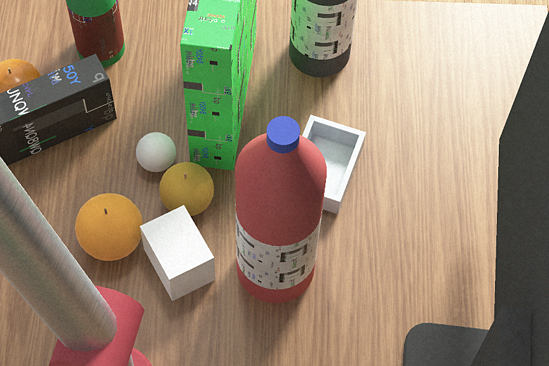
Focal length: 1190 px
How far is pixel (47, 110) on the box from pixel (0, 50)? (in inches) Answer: 7 in
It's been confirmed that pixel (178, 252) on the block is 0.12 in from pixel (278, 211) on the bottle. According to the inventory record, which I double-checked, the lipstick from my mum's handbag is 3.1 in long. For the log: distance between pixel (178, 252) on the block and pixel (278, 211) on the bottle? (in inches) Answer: I think there's been a mix-up: it looks like 8 in, not 0.12 in.
